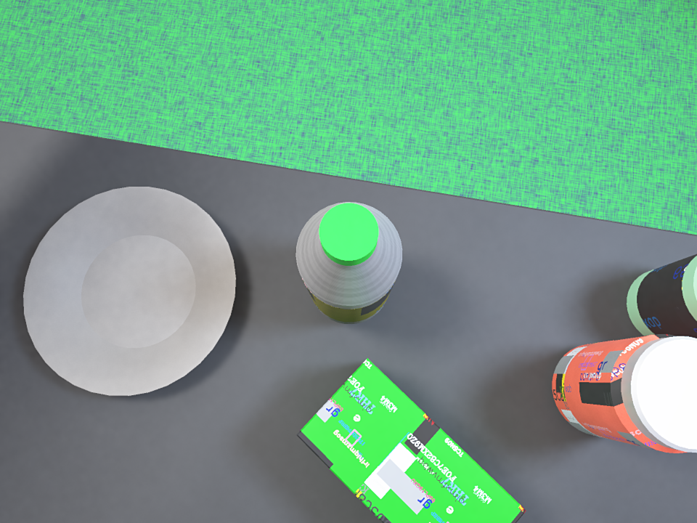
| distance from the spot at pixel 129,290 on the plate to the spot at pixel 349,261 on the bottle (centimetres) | 22.6 |
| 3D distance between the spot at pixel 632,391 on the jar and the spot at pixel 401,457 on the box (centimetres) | 13.5 |
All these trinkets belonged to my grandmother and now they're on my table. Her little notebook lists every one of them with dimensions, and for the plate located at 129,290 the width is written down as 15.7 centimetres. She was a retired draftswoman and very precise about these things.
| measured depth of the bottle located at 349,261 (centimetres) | 26.6 |
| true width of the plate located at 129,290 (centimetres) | 15.7 |
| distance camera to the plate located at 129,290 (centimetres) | 41.3 |
